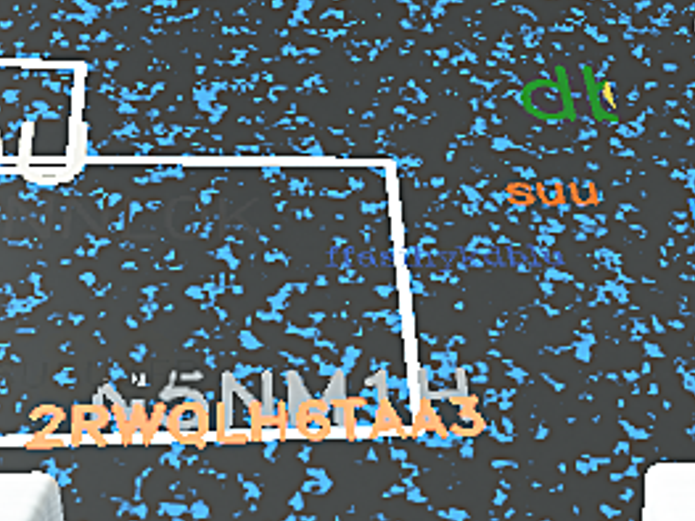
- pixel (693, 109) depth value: 32.9 centimeters
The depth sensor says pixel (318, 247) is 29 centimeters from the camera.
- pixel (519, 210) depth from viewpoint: 30 centimeters
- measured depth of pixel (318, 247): 29 centimeters
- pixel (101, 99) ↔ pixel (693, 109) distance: 13.3 centimeters
